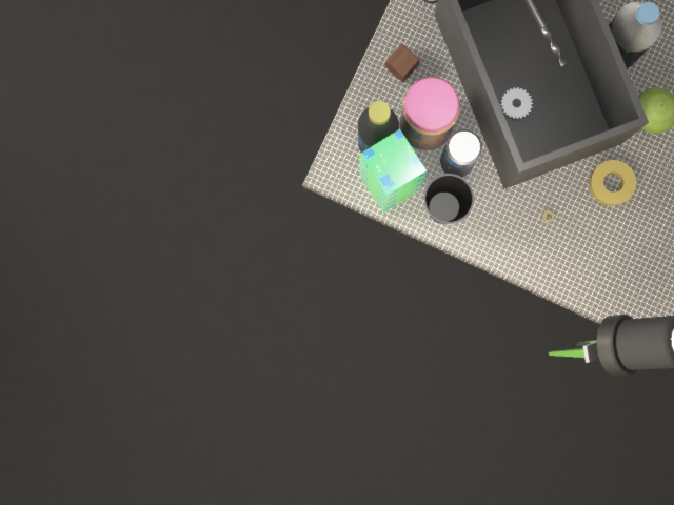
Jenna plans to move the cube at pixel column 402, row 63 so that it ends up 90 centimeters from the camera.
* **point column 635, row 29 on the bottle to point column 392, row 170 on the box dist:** 41 centimeters
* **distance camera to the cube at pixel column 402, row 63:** 174 centimeters
